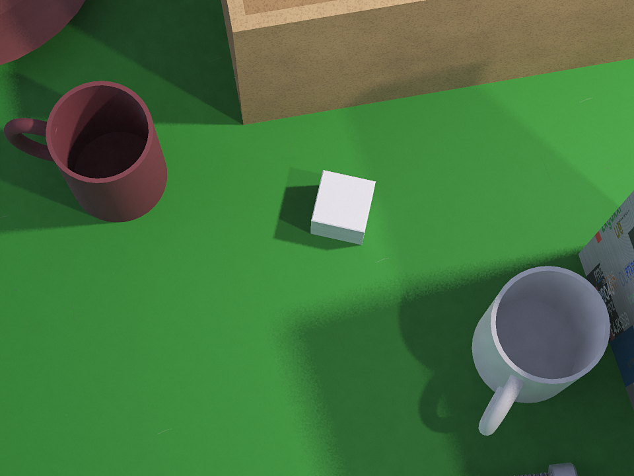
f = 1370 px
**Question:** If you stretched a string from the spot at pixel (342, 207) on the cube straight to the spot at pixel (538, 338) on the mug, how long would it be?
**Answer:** 162 millimeters

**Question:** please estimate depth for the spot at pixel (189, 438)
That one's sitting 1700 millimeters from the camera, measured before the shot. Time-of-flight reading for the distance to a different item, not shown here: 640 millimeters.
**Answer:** That's 1700 millimeters.

